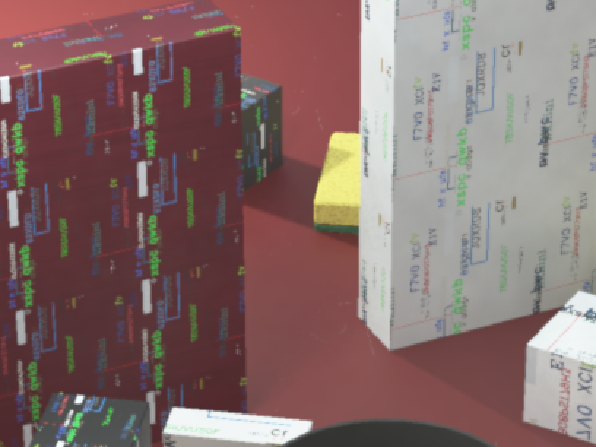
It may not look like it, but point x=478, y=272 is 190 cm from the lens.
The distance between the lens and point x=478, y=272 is 190 cm.
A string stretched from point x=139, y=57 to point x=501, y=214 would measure 34 cm.
